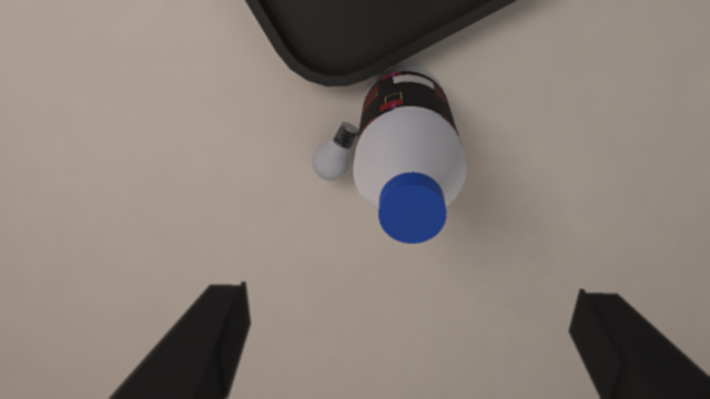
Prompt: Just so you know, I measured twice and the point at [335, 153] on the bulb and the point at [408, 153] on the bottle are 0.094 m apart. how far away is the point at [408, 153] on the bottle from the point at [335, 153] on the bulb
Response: 0.094 m.

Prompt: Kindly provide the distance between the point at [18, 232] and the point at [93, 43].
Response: 0.146 m.

